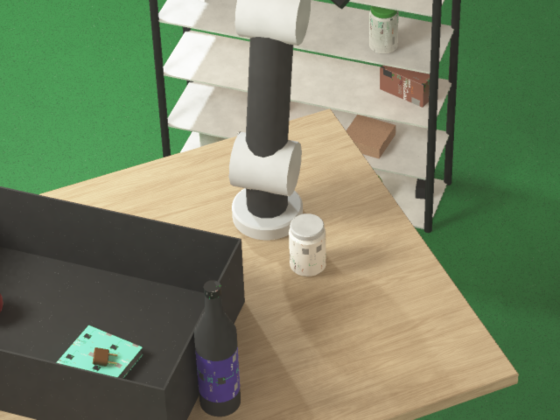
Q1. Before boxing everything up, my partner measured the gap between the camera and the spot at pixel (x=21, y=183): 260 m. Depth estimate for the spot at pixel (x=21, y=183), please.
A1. I think there's been a mix-up: it looks like 5.04 m, not 260 m.

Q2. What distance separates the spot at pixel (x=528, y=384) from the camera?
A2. 4.46 m

